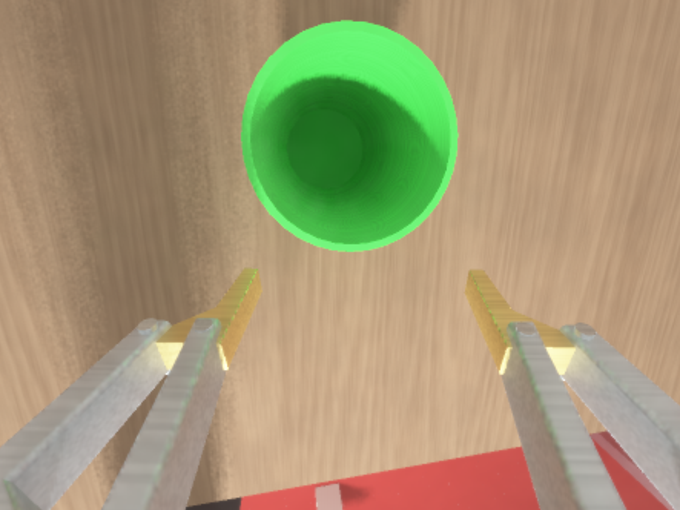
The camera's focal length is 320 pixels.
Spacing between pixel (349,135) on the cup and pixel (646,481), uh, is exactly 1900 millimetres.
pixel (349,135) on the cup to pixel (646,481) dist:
1900 millimetres
